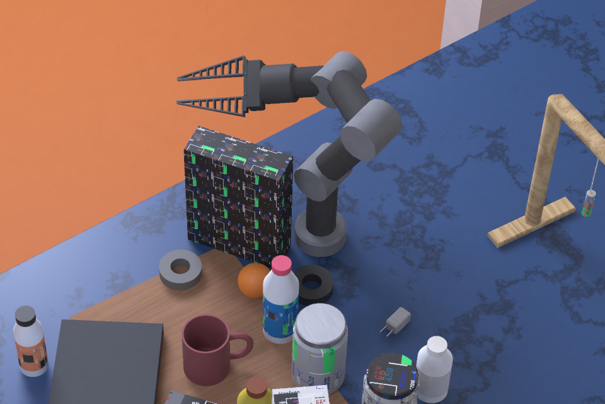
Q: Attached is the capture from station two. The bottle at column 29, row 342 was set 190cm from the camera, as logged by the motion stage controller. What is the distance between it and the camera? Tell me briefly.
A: 190cm.
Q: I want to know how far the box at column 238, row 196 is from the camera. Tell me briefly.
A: 199cm from the camera.
